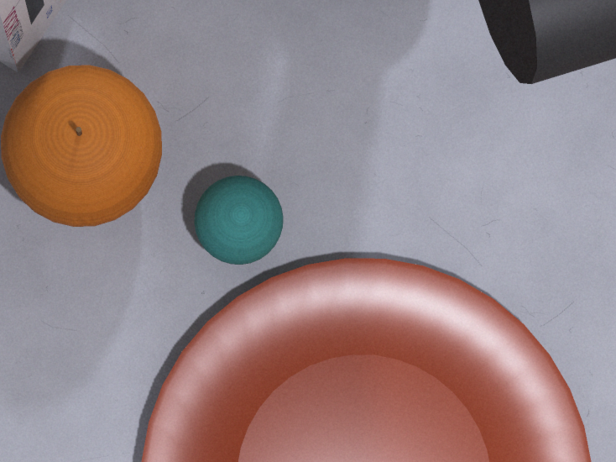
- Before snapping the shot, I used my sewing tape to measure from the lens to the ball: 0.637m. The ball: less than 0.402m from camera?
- No.
